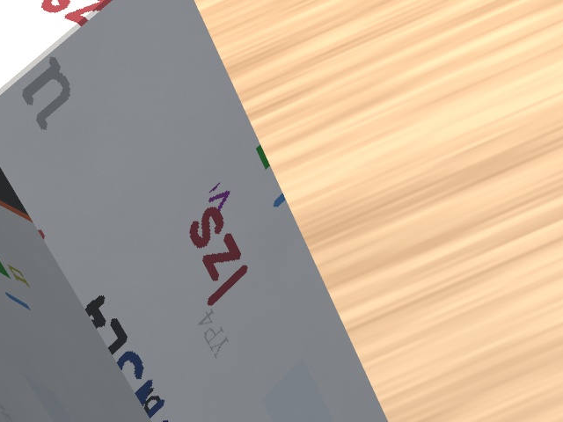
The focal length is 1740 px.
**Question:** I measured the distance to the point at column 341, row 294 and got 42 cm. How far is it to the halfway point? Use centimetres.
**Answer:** 21 cm

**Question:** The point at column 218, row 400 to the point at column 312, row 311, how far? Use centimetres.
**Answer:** 2.5 cm

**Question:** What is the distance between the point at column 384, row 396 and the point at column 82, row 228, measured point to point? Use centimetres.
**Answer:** 12.8 cm

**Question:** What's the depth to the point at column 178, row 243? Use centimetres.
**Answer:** 29.8 cm

